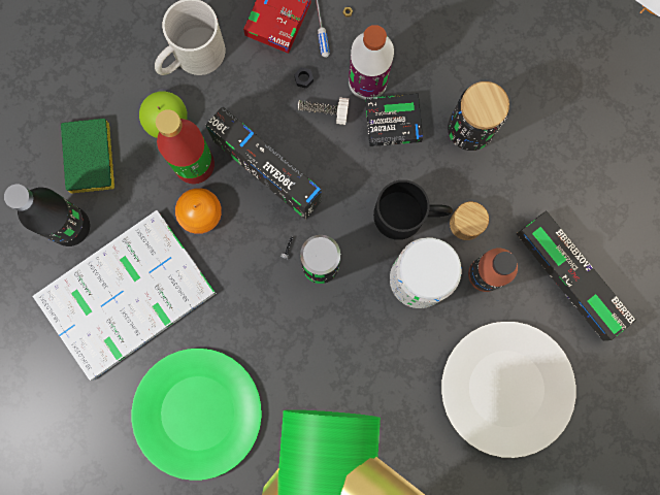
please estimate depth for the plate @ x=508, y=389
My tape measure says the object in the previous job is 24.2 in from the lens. roughly 50.8 in
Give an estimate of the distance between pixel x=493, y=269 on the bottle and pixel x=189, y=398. roughly 18.3 in
